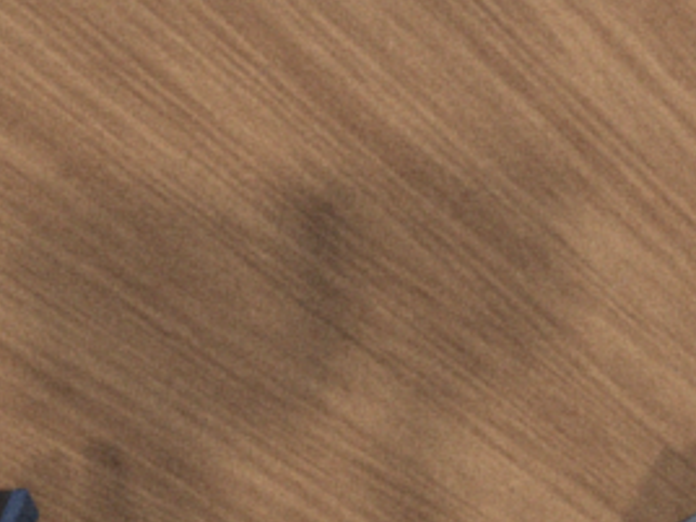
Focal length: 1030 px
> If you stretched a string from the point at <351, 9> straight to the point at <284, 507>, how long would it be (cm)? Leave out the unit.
10.3
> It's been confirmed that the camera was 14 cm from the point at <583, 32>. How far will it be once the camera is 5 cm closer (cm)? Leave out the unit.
9
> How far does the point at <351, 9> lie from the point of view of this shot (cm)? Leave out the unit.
14.3
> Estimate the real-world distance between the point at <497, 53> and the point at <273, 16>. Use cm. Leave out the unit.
3.2
